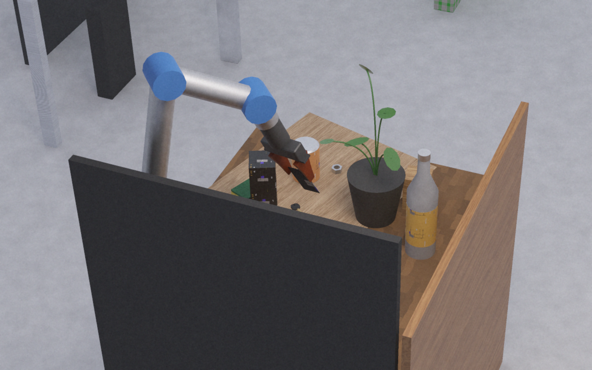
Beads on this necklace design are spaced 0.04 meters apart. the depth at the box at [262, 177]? 3.14 meters
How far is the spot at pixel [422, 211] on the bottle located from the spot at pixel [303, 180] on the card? 0.3 meters
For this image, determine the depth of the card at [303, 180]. 2.98 meters
